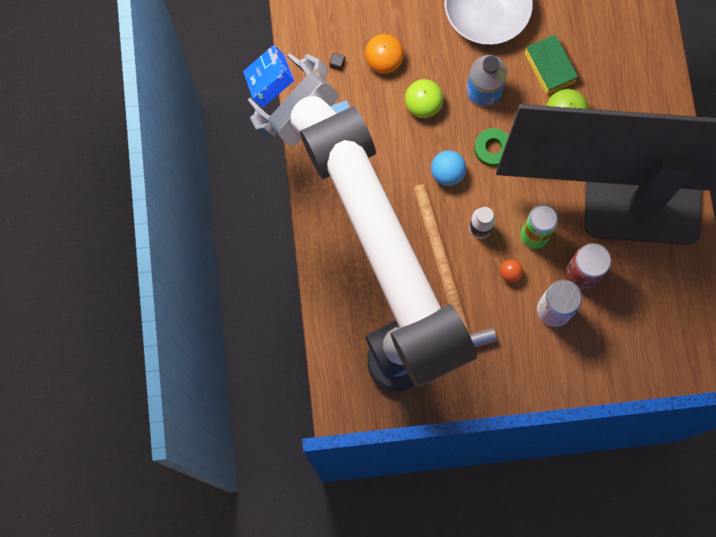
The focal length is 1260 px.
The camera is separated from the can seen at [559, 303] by 2.2 meters.
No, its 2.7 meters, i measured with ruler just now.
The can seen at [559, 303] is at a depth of 2.7 meters.
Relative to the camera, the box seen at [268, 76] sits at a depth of 2.6 meters.
